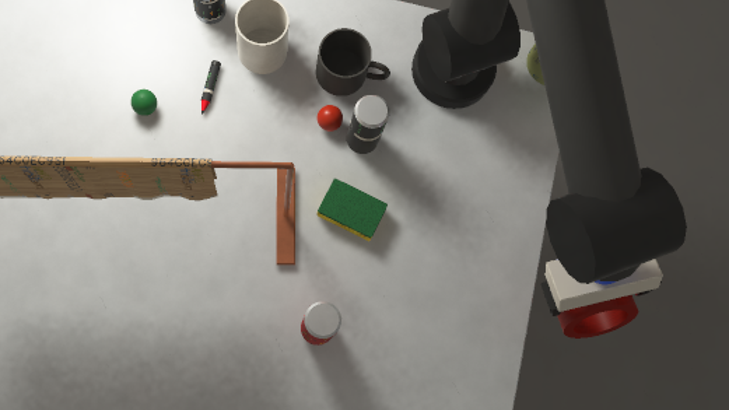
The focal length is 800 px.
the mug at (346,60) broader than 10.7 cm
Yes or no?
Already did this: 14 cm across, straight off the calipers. yes
